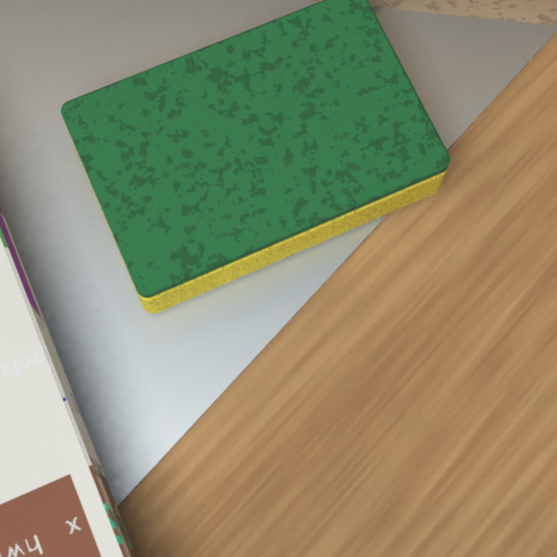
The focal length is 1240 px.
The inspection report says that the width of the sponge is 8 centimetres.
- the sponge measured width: 8 centimetres.
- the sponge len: 12 centimetres.
